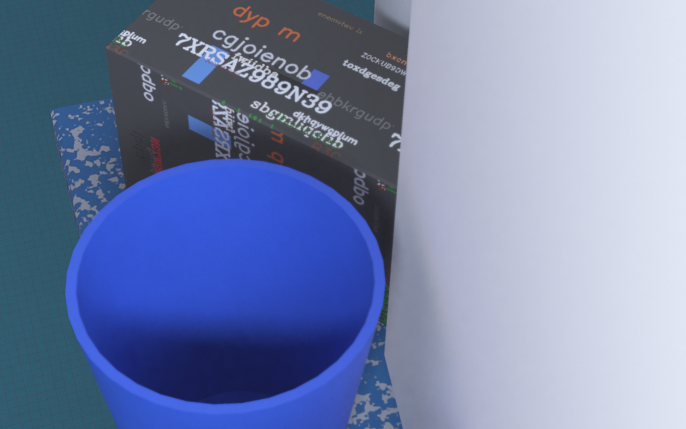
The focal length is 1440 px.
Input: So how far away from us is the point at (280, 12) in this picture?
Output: It's roughly 53 cm from the lens.
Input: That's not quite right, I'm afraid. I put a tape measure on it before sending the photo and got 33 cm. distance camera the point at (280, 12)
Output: The depth is 33 cm.
